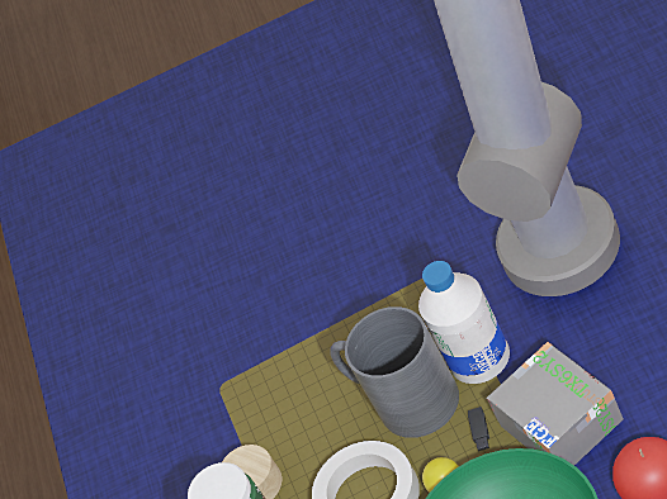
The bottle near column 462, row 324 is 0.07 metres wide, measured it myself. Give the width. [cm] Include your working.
Actual span = 7.0 cm, as given
There's nothing to calculate: the width is 7.0 cm.
